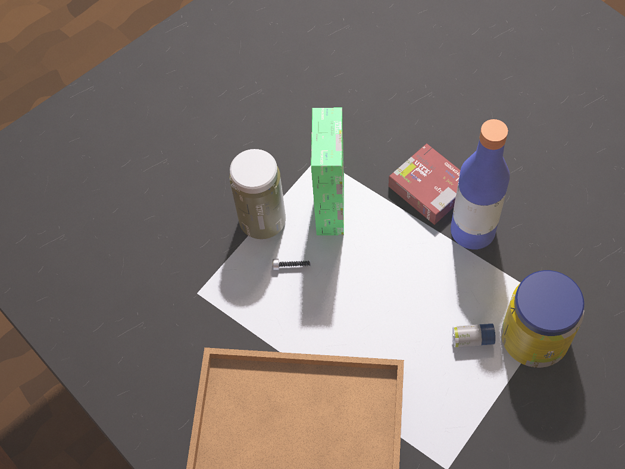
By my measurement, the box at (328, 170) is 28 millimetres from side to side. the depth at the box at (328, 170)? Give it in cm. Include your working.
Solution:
Real size = 2.8 cm (your figure)
Edge pixels: (311, 171), (343, 171)
Size in the image = 343 − 311 = 32 px
Focal length ≈ 960 px
Distance from the camera = focal length × real size ÷ size in the image = 960 × 2.8 ÷ 32 = 84.0 cm
